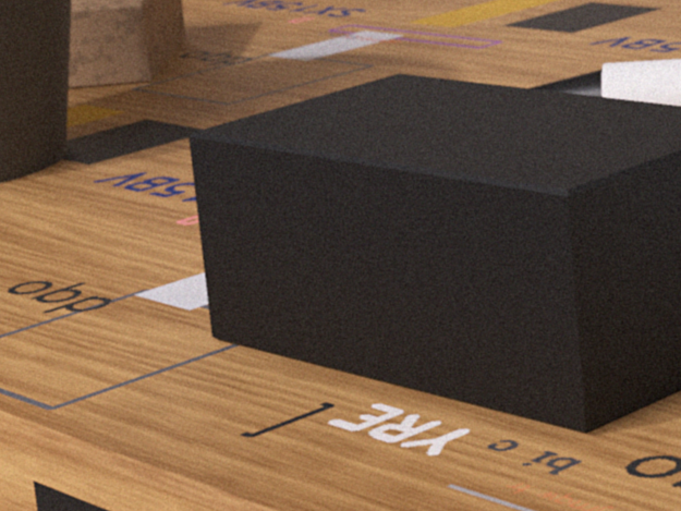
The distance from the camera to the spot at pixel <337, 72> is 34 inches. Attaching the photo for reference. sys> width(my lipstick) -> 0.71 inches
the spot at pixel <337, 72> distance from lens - 34 inches
